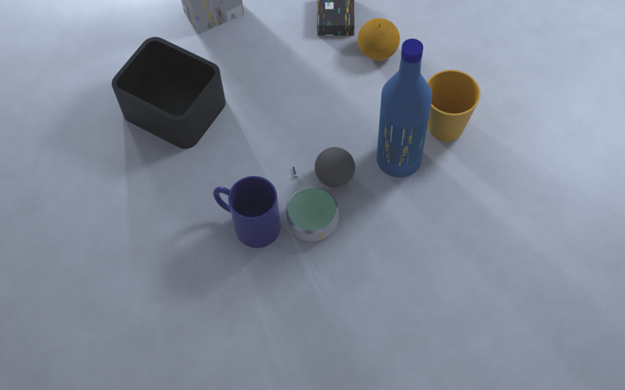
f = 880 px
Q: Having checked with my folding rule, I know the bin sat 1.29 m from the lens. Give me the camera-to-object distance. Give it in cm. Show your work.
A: Depth = 129.0 cm (given)
No estimate is needed, so the answer is 129.0 cm.
